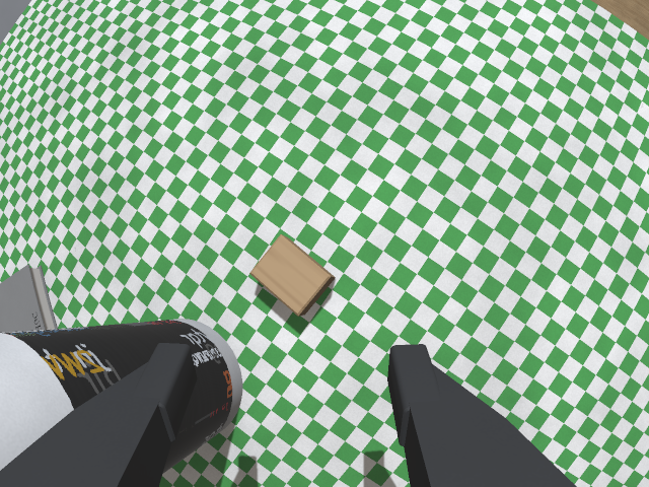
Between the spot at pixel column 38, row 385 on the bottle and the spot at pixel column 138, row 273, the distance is 5.8 inches.
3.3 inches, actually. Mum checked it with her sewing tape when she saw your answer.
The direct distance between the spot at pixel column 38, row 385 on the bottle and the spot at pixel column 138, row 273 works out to 3.3 inches.
